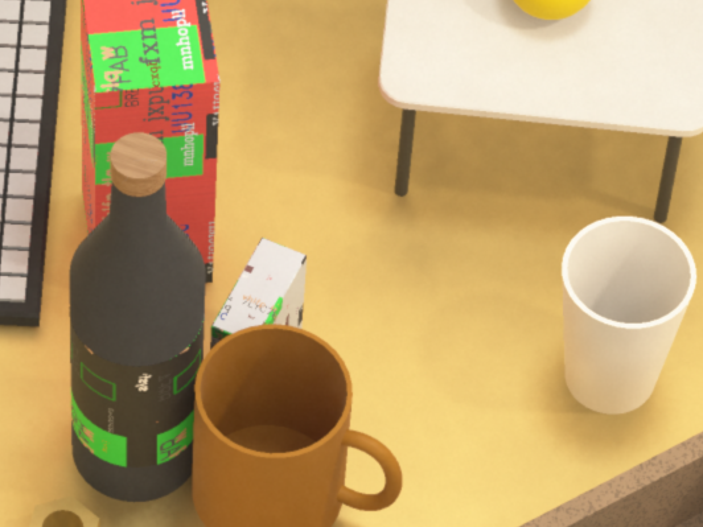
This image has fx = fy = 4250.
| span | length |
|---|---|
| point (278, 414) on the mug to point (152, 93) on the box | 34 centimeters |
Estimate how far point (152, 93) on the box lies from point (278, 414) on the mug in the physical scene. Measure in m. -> 0.34 metres
